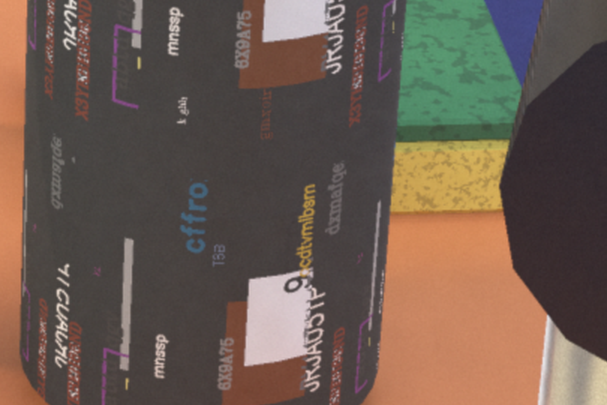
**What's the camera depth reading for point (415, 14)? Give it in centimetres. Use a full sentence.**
Measured from the camera, point (415, 14) is 90.8 cm away.

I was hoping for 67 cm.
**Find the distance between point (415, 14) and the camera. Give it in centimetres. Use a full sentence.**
The z-distance from the camera to point (415, 14) is 90.8 cm.

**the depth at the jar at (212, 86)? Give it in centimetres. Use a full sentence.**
The distance from the camera to the jar at (212, 86) is 72.8 cm.

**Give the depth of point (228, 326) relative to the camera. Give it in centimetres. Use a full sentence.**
Seen from the camera, point (228, 326) lies at a depth of 75.5 cm.

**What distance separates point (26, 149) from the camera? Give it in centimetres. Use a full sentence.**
Measured from the camera, point (26, 149) is 77 cm away.

